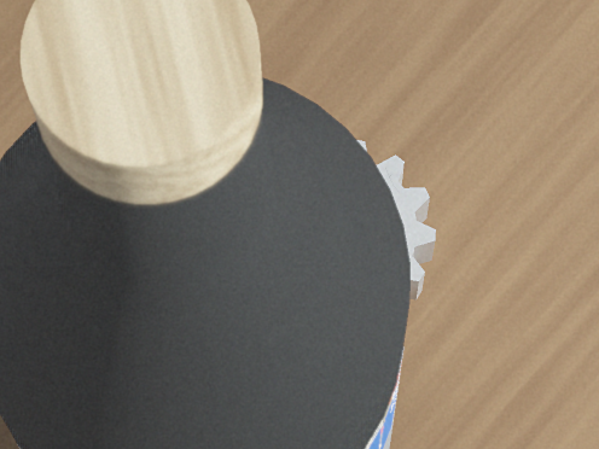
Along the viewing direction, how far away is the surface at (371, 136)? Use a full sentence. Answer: The z-distance from the camera to the surface at (371, 136) is 25.2 inches.
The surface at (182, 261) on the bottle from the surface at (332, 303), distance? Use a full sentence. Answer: In the real scene, the surface at (182, 261) on the bottle and the surface at (332, 303) are separated by 1.9 inches, point to point.
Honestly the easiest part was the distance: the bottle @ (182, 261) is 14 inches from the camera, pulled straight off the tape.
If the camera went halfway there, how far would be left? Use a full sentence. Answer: That comes to 7 inches.
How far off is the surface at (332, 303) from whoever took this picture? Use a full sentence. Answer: Along the camera's viewing axis, the surface at (332, 303) is 15.6 inches out.
